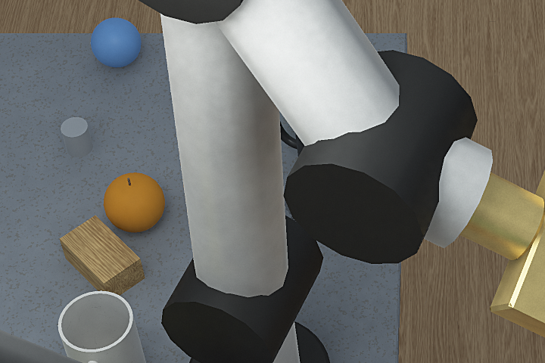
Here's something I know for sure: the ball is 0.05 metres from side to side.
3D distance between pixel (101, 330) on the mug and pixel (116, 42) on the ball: 0.35 metres.
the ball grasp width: 0.05 metres.
